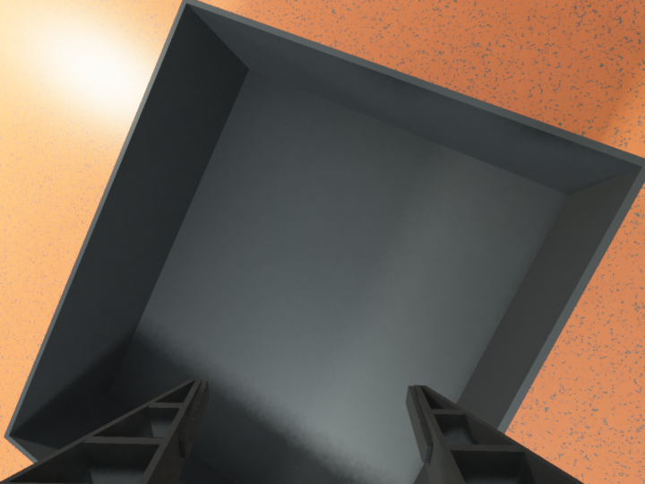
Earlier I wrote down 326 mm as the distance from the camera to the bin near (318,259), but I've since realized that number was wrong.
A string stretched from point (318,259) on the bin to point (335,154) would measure 79 mm.
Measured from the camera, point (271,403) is 280 mm away.
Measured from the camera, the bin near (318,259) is 273 mm away.
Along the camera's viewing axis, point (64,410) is 279 mm out.
